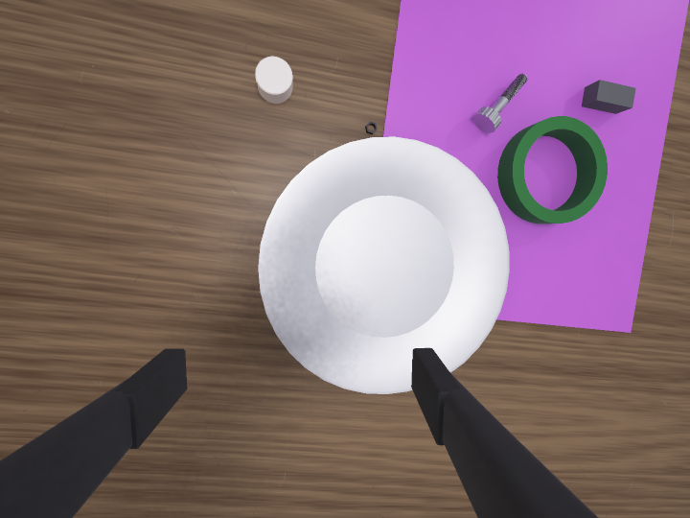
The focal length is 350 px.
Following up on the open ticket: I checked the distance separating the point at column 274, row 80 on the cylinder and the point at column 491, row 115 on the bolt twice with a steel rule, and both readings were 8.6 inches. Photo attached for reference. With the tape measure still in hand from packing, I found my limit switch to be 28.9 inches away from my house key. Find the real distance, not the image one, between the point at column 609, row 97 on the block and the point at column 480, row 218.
7.7 inches
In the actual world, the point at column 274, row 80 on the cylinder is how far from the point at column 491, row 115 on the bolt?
8.6 inches
